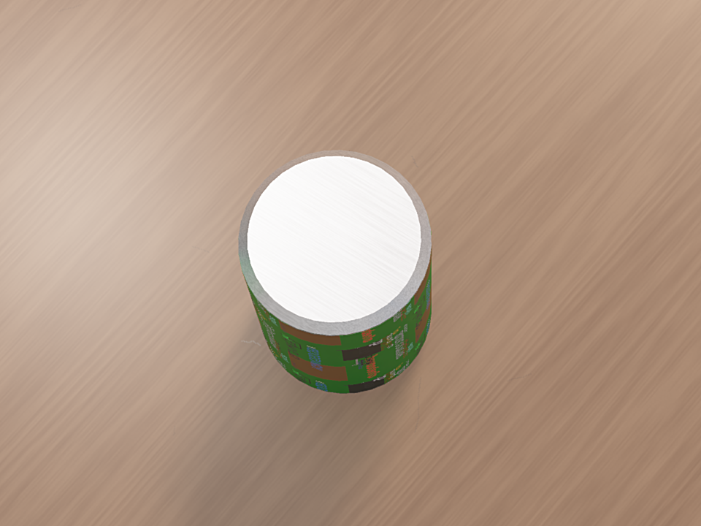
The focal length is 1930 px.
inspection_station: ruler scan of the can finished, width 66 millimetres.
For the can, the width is 66 millimetres.
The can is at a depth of 671 millimetres.
